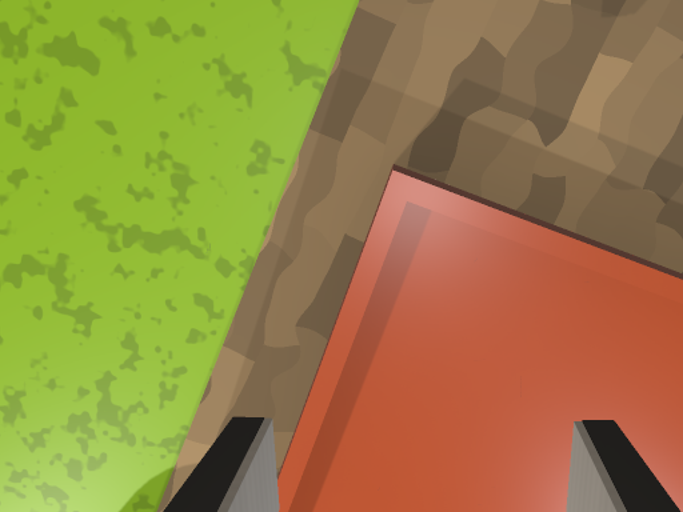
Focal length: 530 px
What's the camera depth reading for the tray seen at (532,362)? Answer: 18 cm
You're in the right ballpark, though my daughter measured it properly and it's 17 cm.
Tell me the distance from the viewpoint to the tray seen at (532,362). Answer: 17 cm
